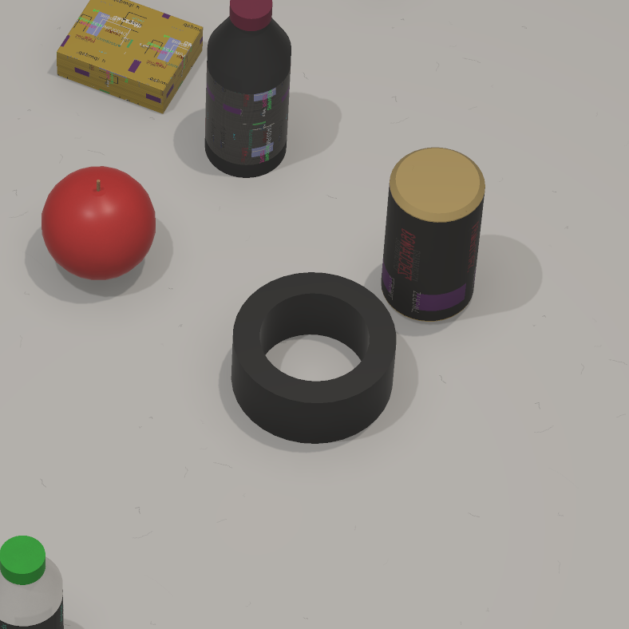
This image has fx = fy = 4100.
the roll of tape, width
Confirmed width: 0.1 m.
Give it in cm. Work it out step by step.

Real size ≈ 10.0 cm (as stated)
There's nothing to calculate: the width is 10.0 cm.
